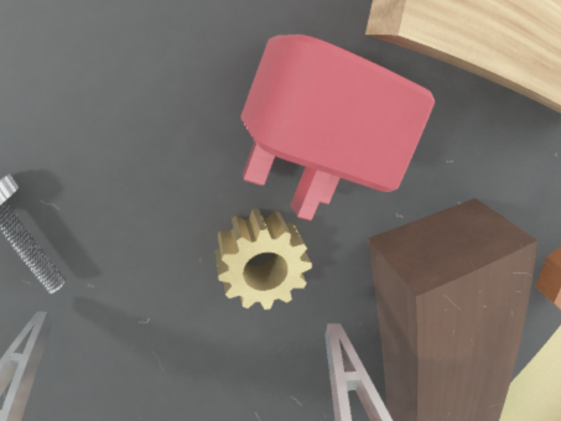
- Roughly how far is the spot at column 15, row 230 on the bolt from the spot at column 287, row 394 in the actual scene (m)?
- about 0.138m
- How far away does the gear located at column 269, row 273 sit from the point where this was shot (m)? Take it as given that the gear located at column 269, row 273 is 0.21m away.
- 0.21m
